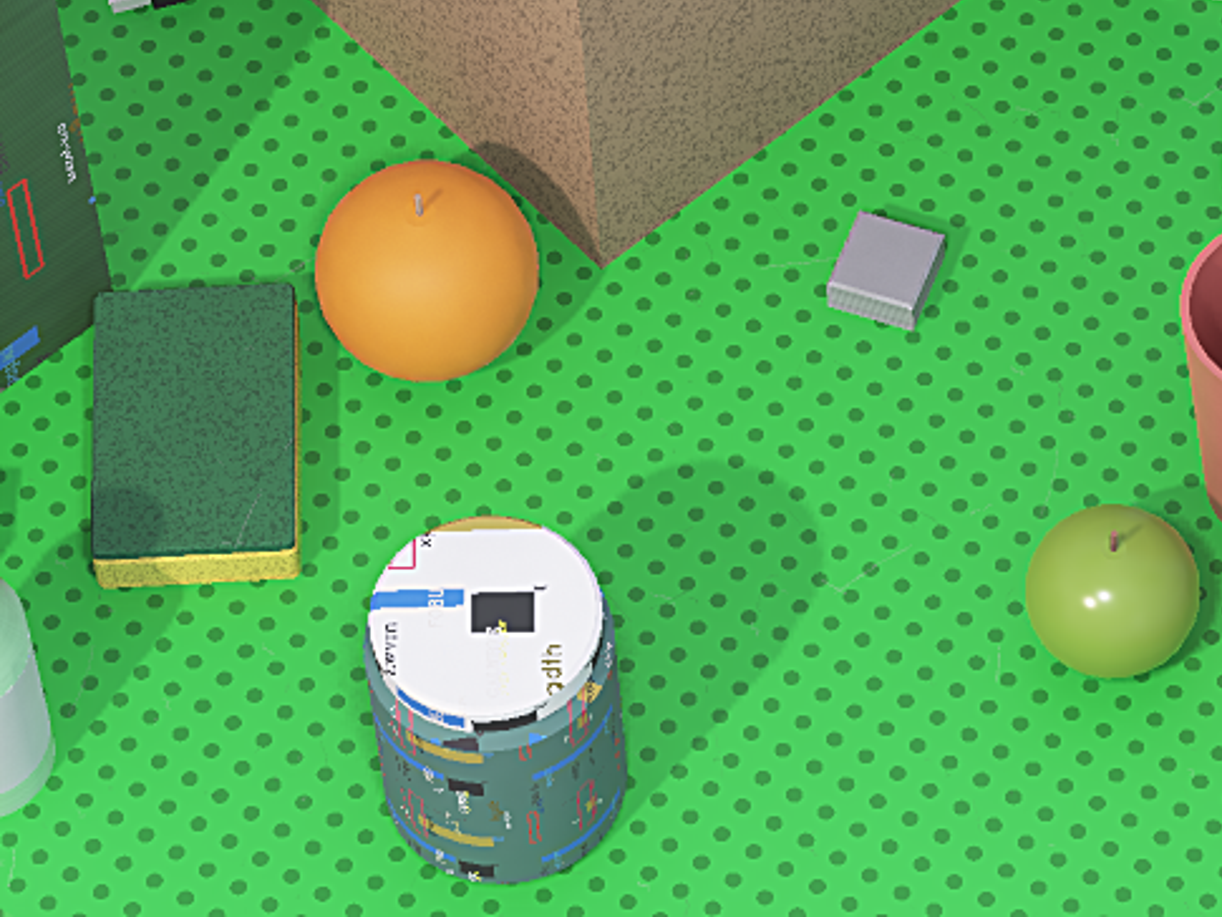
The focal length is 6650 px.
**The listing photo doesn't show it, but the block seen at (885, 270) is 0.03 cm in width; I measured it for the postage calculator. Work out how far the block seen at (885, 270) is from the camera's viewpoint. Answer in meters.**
around 2.39 metres

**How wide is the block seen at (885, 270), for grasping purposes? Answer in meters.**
That 0.03 cm doesn't fit this picture. I'd estimate 0.03 metres.

